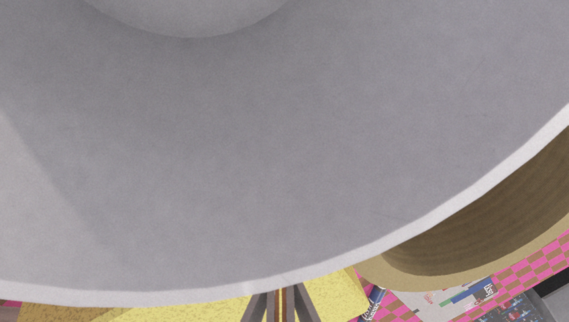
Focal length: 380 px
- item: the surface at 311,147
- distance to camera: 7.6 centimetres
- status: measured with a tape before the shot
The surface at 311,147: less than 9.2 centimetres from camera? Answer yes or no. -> yes
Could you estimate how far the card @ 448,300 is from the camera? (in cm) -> about 30.6 centimetres
